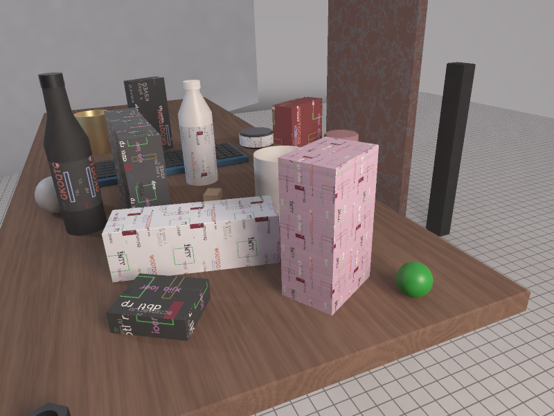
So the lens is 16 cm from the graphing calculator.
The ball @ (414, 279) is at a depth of 46 cm.
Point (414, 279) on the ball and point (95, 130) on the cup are 83 cm apart.
